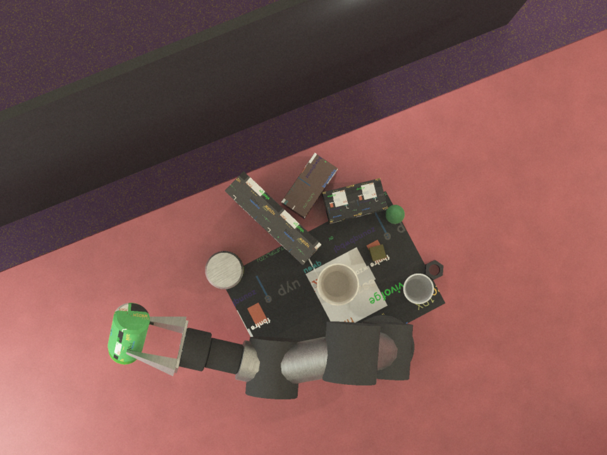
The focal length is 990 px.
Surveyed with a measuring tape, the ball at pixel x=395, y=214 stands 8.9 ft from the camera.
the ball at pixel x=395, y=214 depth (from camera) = 8.9 ft.
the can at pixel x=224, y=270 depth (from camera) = 8.9 ft.
